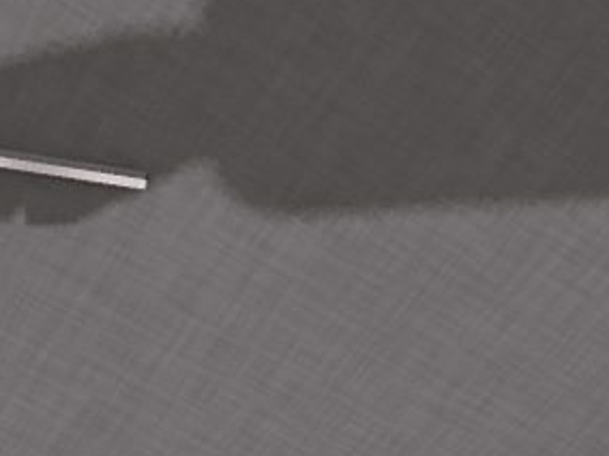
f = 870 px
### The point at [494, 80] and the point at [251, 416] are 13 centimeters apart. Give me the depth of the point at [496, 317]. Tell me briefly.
The point at [496, 317] is at a depth of 27.1 centimeters.

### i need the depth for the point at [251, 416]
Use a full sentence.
In camera coordinates, the point at [251, 416] has a depth of 28.1 centimeters.

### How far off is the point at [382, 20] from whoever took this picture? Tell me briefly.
The point at [382, 20] sits 23.2 centimeters from the camera.

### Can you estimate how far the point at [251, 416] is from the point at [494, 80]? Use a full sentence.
The vector from the point at [494, 80] to the point at [251, 416] has a length of 13 centimeters.

